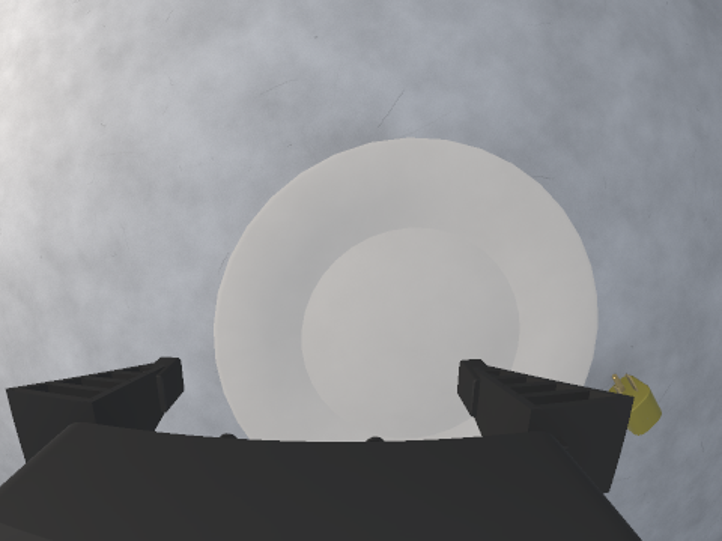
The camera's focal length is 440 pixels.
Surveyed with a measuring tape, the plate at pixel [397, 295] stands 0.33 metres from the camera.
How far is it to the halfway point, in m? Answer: 0.165 metres
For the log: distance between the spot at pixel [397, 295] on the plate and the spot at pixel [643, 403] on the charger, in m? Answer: 0.237 metres
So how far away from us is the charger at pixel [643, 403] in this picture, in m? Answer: 0.314 metres
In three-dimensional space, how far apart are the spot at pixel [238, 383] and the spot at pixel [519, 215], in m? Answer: 0.248 metres
